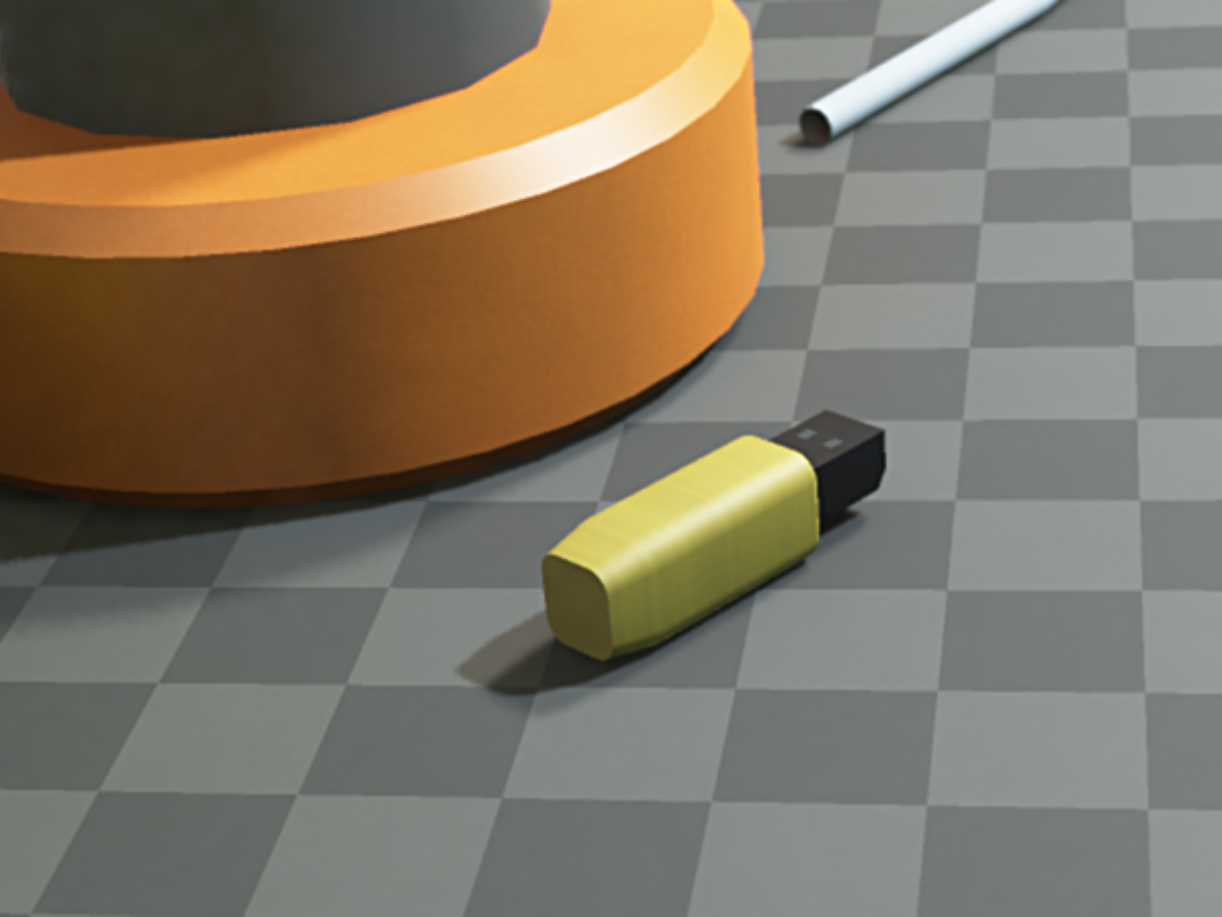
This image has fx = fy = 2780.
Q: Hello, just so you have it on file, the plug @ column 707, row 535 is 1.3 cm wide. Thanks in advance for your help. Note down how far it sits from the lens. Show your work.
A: True span ≈ 1.3 cm (from the question)
Edge pixels: (684, 469), (749, 589)
Span in pixels = sqrt((749 - 684)^2 + (589 - 469)^2) = 136 px
Depth = focal length * true span / span in pixels = 2780 * 1.3 / 136 = 26.6 cm
